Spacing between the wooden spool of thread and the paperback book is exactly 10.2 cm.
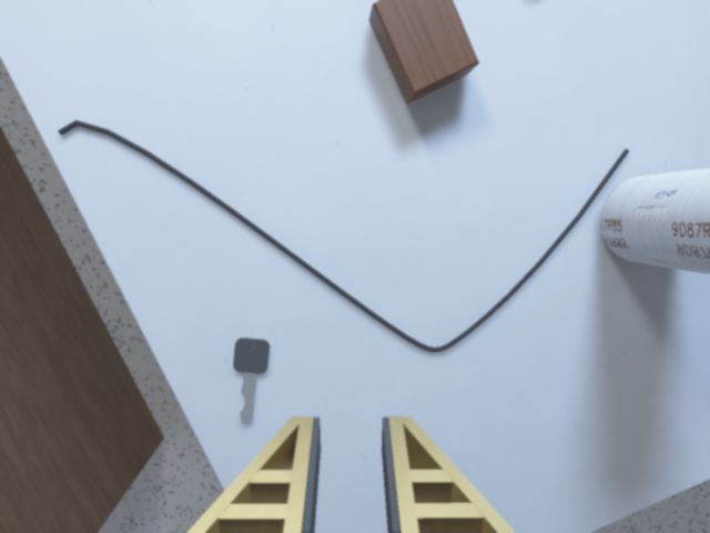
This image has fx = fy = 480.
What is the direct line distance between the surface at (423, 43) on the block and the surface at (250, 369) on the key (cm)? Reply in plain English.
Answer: The distance from the surface at (423, 43) on the block to the surface at (250, 369) on the key is 21.1 centimeters.
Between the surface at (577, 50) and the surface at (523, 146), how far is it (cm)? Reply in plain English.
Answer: The distance from the surface at (523, 146) to the surface at (577, 50) is 6.4 centimeters.
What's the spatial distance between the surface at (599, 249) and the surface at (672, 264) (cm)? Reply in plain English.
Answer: Straight-line distance, the surface at (599, 249) to the surface at (672, 264): 5.3 centimeters.
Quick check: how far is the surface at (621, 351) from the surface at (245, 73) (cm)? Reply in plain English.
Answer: The straight-line distance between the surface at (621, 351) and the surface at (245, 73) is 29 centimeters.
